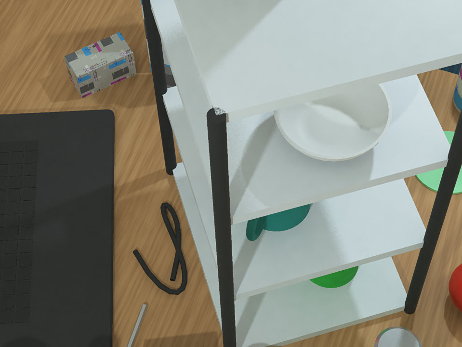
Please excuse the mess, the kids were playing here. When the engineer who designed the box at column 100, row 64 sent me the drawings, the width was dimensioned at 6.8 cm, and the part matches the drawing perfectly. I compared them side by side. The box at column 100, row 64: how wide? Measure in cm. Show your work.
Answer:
Real size = 6.8 cm (your figure)
So the width is 6.8 cm.
